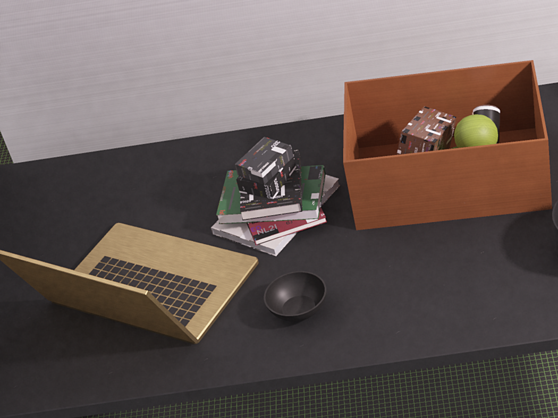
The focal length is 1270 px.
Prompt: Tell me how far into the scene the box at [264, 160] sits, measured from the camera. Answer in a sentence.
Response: The camera is separated from the box at [264, 160] by 2.44 m.

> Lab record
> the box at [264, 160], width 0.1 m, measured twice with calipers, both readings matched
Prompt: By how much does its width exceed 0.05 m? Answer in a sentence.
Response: It works out to 0.05 m.

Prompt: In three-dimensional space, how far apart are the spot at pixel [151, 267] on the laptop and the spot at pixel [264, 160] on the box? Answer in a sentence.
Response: The direct distance between the spot at pixel [151, 267] on the laptop and the spot at pixel [264, 160] on the box works out to 0.3 m.

